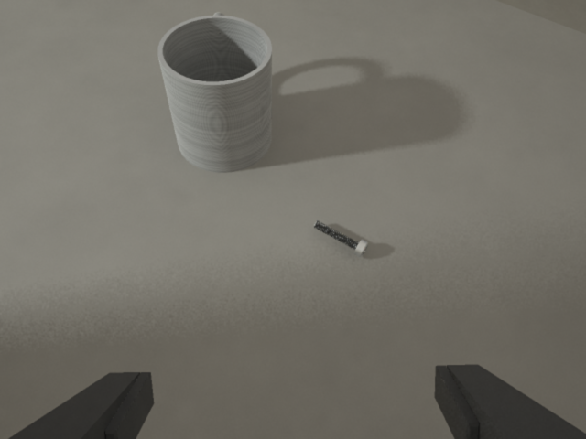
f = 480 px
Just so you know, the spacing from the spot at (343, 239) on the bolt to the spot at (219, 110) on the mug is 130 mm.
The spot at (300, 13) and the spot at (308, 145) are 202 mm apart.
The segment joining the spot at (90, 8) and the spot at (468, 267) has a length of 472 mm.
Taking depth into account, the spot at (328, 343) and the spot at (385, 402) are 51 mm apart.
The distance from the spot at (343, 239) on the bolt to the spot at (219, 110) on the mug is 130 mm.
